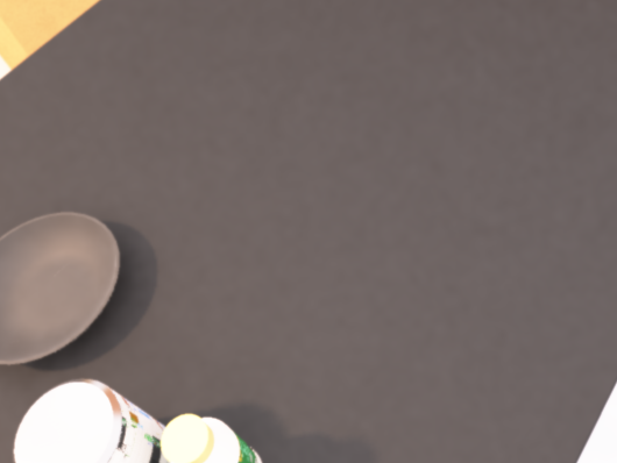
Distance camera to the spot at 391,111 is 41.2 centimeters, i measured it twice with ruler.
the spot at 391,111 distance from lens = 41.2 centimeters
